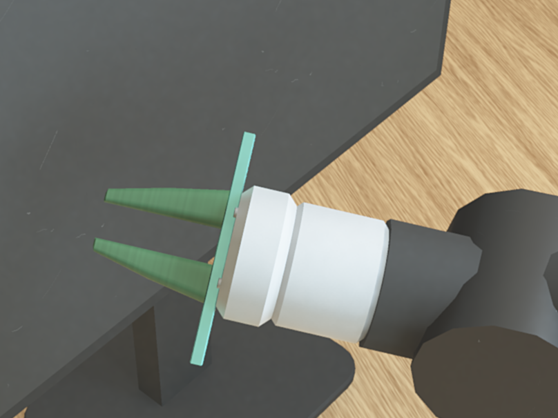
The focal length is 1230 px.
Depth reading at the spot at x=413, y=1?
I'd say 912 millimeters.
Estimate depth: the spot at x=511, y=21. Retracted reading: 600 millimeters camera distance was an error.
The depth is 1307 millimeters.
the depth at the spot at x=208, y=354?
About 950 millimeters.
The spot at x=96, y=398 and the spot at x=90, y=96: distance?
I'd say 337 millimeters.
